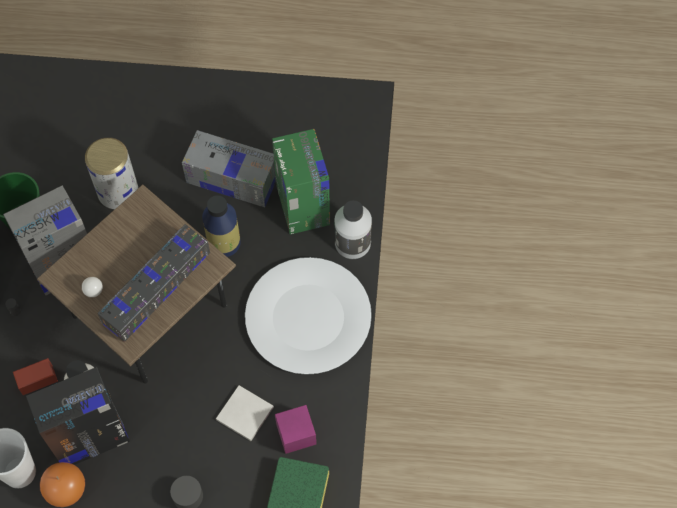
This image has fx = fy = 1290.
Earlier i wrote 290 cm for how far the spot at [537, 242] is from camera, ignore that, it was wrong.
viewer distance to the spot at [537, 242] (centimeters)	281
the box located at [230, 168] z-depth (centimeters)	203
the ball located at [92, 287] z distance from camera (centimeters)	183
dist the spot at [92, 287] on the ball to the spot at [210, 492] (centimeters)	34
